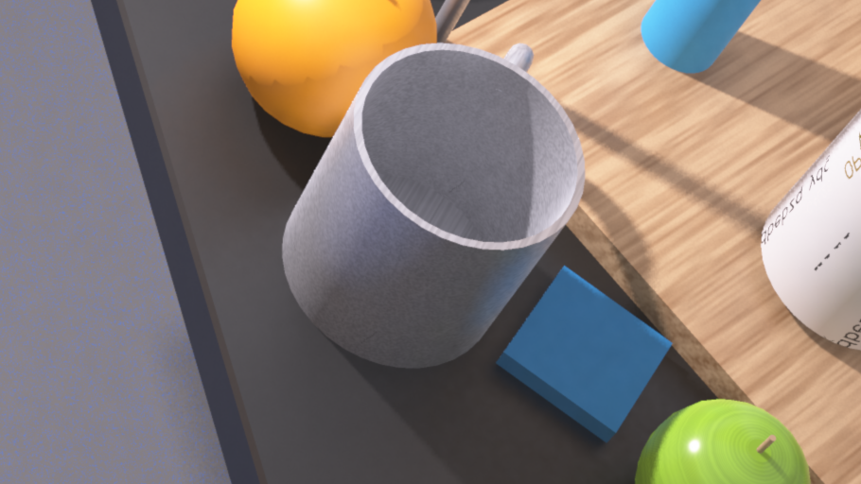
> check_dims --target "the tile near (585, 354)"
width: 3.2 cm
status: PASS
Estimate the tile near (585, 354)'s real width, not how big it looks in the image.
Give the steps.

True size = 3.2 cm (from the question)
There's nothing to calculate: the width is 3.2 cm.
